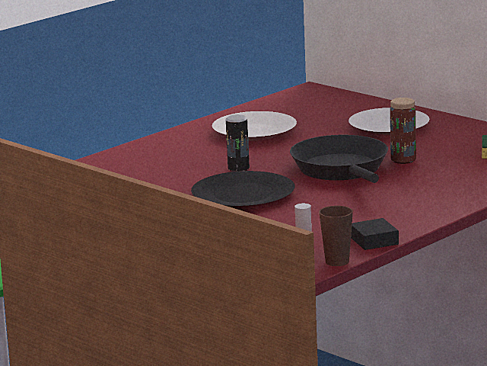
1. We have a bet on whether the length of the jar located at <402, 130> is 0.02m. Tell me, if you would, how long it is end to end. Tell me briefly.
Somewhere around 0.16m.
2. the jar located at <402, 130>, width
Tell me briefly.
Somewhere near 0.06m.
